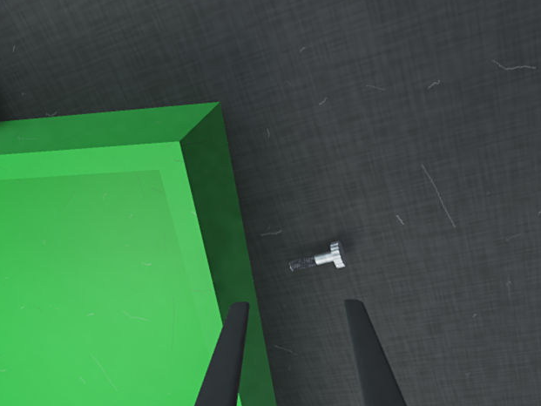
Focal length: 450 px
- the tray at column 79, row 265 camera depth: 19 cm
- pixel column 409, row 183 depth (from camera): 15 cm
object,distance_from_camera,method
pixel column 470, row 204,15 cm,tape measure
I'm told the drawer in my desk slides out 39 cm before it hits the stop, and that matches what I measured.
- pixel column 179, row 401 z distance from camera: 22 cm
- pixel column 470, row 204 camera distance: 15 cm
